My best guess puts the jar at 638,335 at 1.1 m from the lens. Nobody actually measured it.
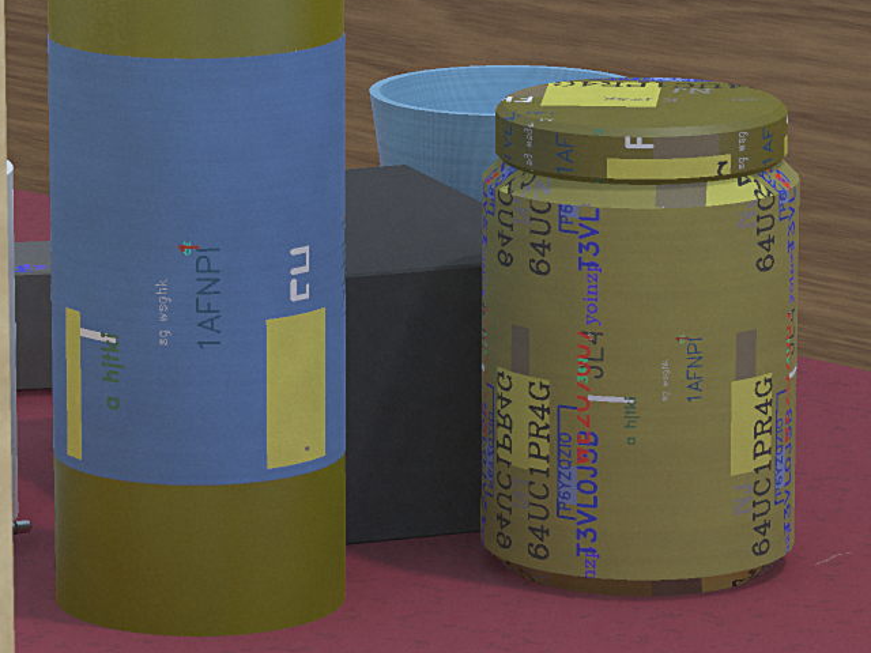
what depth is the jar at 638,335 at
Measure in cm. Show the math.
True size ≈ 8.2 cm
Endpoints: (482, 336), (796, 336)
Size in the image = 796 - 482 = 314 px
Focal length ≈ 5710 px
Distance = focal length * true size / size in the image = 5710 * 8.2 / 314 = 149.1 cm
